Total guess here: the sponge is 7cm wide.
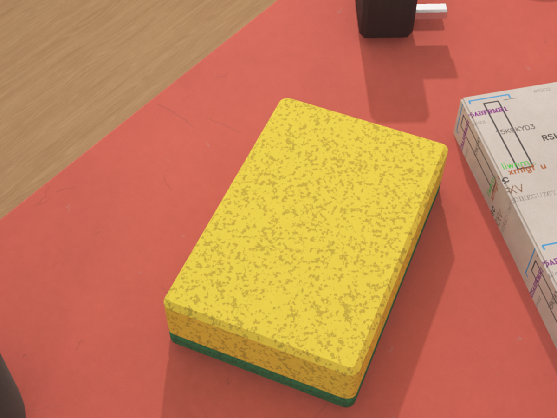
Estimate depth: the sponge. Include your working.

True span ~ 7.6 cm
Edges: (218, 207), (403, 281)
Span in the image = sqrt((403 - 218)**2 + (281 - 207)**2) = 199 px
Focal length ~ 890 px
Depth = focal length * true span / span in the image = 890 * 7.6 / 199 = 34.0 cm
